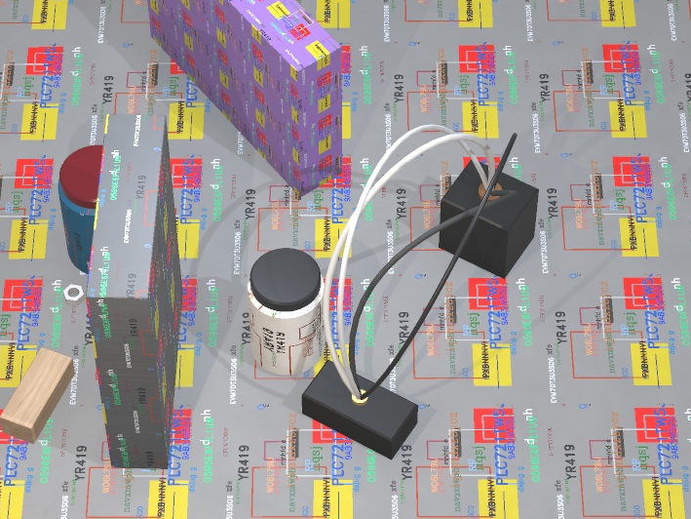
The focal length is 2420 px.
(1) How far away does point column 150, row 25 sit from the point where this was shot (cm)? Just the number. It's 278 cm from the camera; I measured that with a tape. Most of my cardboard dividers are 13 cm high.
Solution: 278
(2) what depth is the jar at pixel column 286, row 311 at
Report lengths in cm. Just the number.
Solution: 242
